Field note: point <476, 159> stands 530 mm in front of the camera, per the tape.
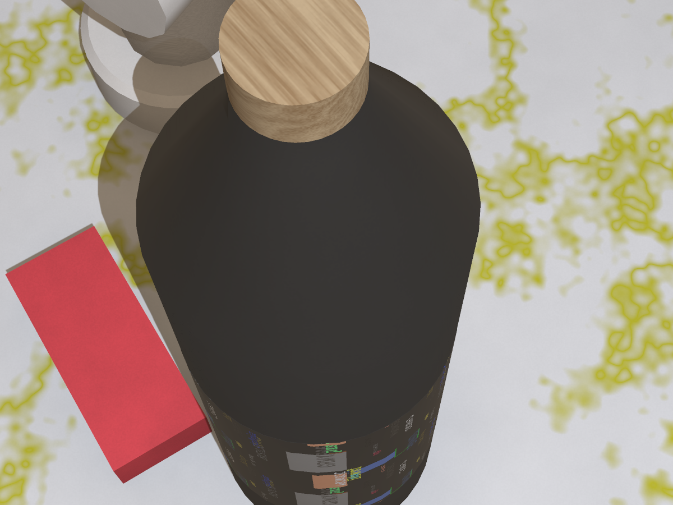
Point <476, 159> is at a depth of 530 mm.
